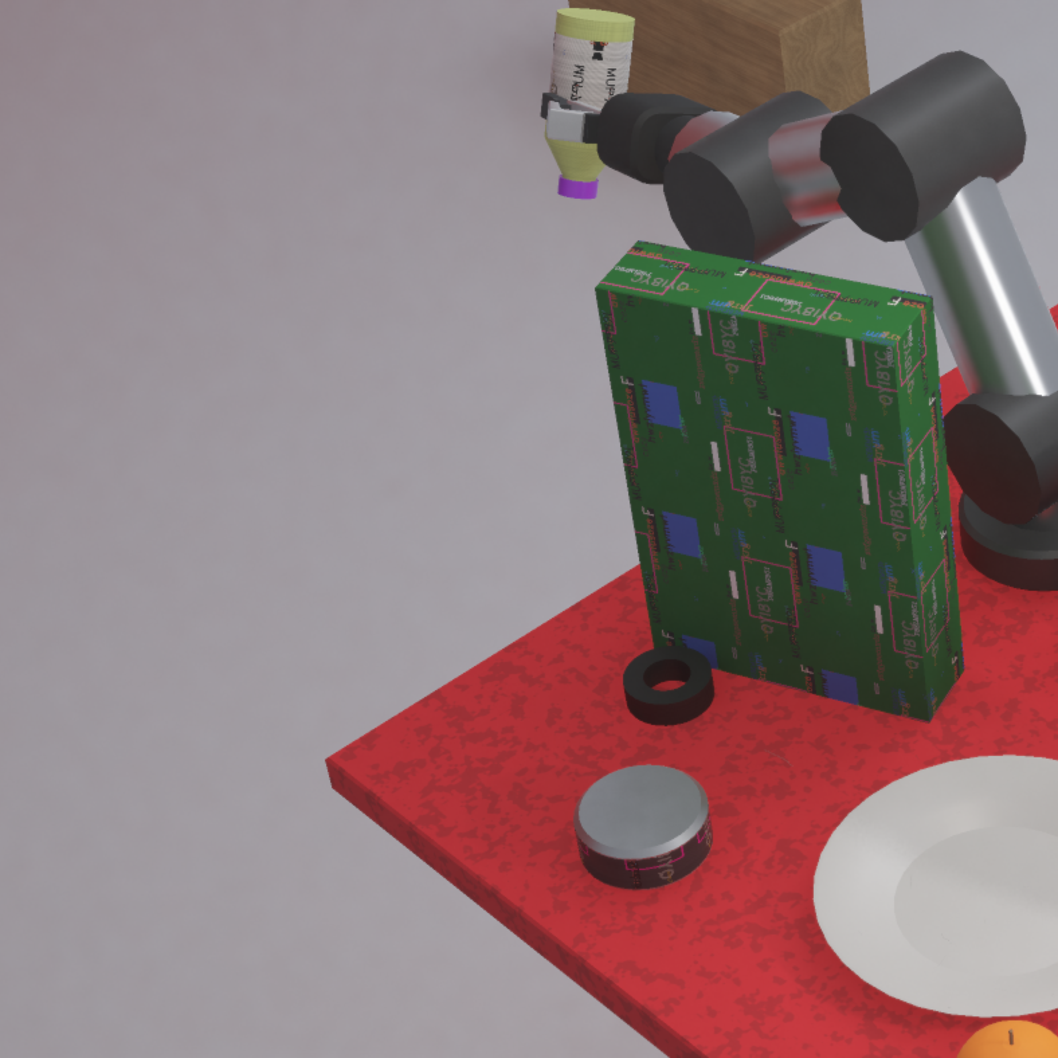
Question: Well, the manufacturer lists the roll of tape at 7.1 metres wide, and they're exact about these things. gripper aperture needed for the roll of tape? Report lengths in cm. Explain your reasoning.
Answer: 7.1 metres can't be right, so I'll go by the picture.
Depth ≈ 207.7 cm
Edge pixels: (624, 693), (712, 678)
Span in the image = √((712 − 624)² + (693 − 678)²) = 89 px
Focal length ≈ 3150 px
Physical span = depth × span in the image ÷ focal length = 207.7 × 89 ÷ 3150 = 5.9 cm
